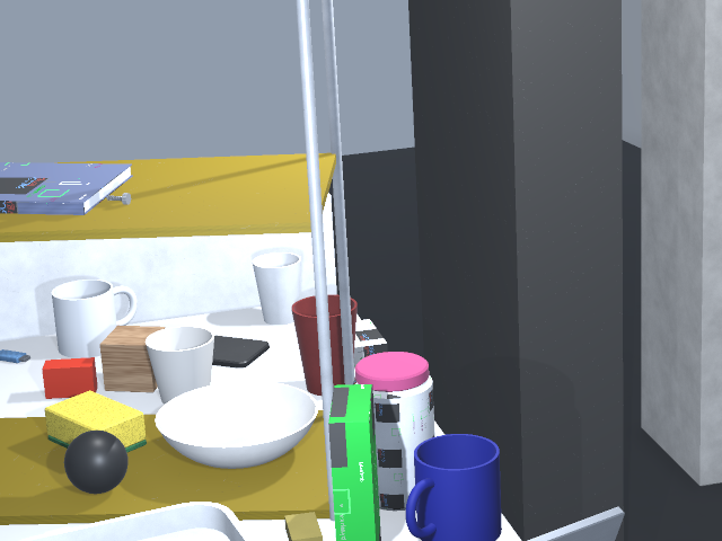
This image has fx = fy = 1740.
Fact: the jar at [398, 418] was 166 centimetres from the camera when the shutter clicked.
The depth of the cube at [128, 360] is 200 centimetres.
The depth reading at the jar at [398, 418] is 166 centimetres.
